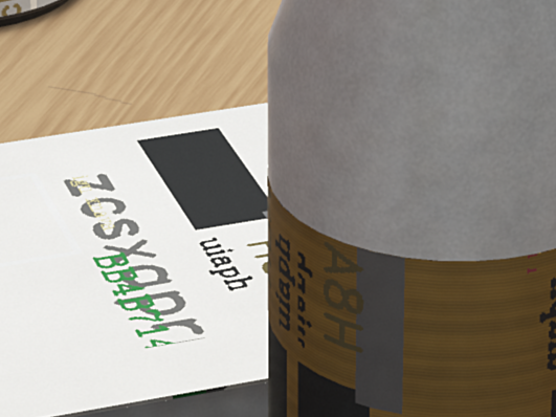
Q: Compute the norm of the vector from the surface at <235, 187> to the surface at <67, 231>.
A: 1.6 inches
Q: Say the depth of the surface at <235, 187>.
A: 28.7 inches
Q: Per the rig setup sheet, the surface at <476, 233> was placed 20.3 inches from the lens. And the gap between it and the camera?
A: 20.3 inches
